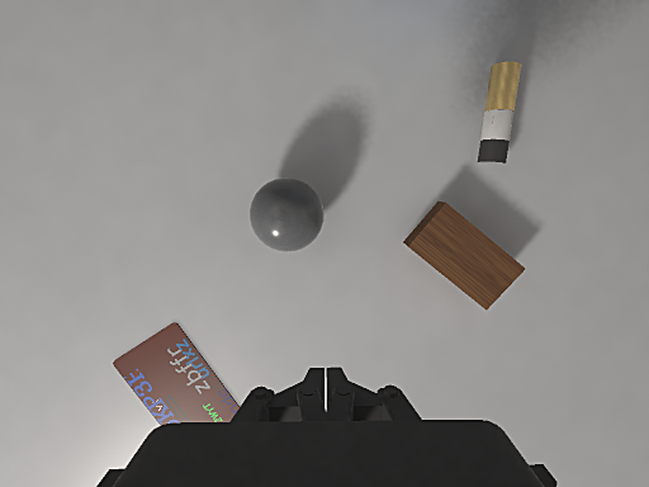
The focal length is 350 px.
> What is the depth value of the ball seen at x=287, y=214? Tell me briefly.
Relative to the camera, the ball seen at x=287, y=214 sits at a depth of 166 millimeters.
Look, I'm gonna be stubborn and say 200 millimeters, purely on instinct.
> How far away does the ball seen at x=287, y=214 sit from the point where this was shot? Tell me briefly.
The ball seen at x=287, y=214 sits 166 millimeters from the camera.
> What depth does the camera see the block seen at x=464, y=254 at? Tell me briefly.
The camera sees the block seen at x=464, y=254 at a depth of 190 millimeters.
